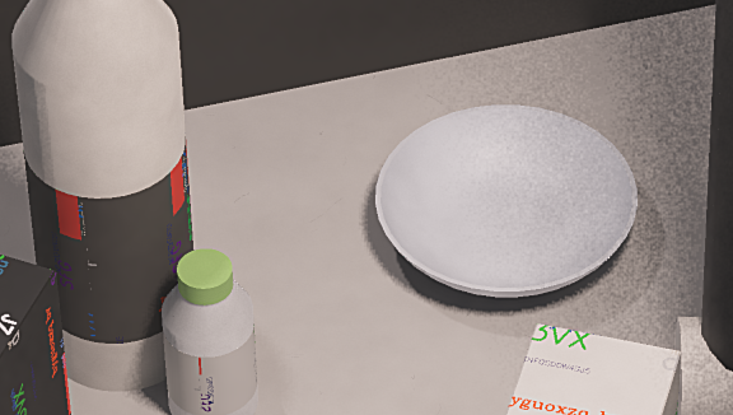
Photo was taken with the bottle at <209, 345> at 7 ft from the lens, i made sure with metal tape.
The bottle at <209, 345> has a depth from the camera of 7 ft.
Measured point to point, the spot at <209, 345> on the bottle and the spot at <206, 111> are 1 ft apart.
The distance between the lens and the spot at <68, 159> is 7 ft.
